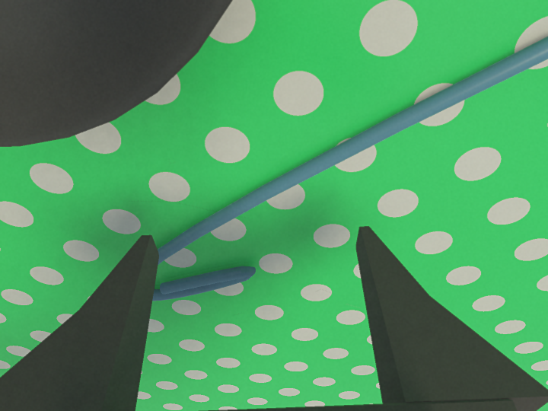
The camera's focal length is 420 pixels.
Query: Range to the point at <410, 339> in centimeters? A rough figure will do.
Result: Seen from the camera, the point at <410, 339> lies at a depth of 8 centimeters.
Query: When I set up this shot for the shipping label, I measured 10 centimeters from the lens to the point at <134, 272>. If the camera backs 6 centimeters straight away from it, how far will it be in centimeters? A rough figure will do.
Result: It works out to 16 centimeters.
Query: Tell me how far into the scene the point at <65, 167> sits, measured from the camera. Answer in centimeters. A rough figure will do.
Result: The distance between the lens and the point at <65, 167> is 14 centimeters.
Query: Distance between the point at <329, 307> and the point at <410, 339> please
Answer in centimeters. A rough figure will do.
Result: Going straight from the point at <329, 307> to the point at <410, 339> covers 12 centimeters.
